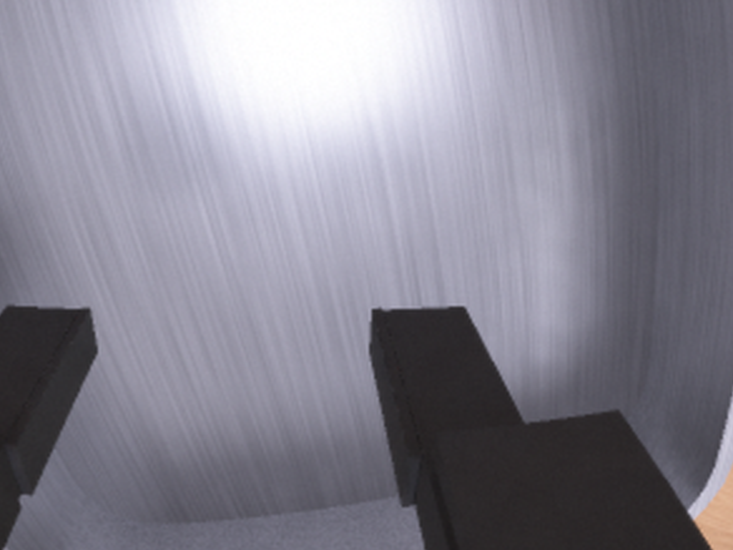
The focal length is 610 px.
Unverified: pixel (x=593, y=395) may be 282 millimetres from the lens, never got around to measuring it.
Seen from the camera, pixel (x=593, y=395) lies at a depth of 181 millimetres.
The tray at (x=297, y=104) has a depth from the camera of 132 millimetres.
